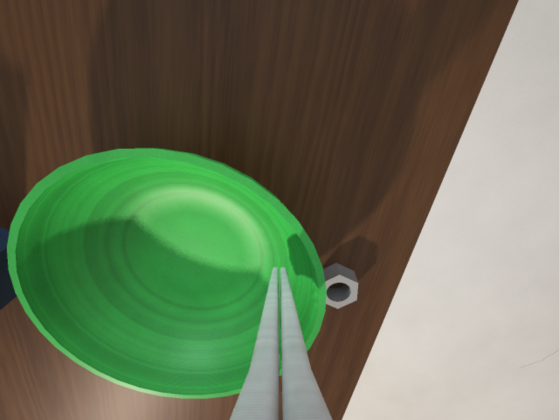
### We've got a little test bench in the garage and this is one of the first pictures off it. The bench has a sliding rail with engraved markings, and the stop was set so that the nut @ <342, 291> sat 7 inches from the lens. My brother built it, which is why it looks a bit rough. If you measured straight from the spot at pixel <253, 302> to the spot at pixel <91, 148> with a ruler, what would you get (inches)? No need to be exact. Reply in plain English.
Straight line: 5 inches.

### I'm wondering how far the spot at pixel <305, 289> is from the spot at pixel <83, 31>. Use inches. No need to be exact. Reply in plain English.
Straight line: 6 inches.

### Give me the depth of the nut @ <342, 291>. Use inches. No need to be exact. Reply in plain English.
It's 7 inches away.

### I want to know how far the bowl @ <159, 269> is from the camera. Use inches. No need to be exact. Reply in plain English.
7 inches from the camera.

